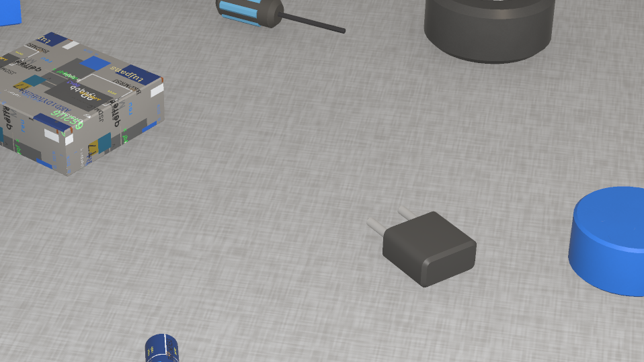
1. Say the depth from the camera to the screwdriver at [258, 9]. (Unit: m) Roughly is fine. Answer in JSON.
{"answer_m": 0.98}
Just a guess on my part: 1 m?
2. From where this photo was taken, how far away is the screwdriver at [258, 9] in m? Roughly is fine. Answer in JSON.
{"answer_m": 0.98}
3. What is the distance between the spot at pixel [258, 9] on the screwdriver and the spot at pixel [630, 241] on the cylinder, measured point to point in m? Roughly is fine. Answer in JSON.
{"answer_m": 0.31}
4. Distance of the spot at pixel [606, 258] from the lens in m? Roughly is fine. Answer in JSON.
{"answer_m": 0.76}
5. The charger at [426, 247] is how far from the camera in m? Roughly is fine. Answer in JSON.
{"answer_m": 0.77}
